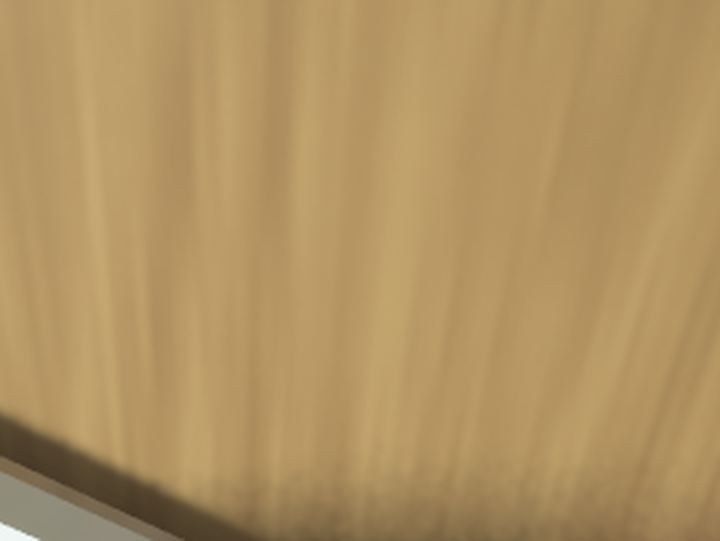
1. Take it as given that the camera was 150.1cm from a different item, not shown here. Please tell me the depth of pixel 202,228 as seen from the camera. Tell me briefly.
Around 10.9cm.
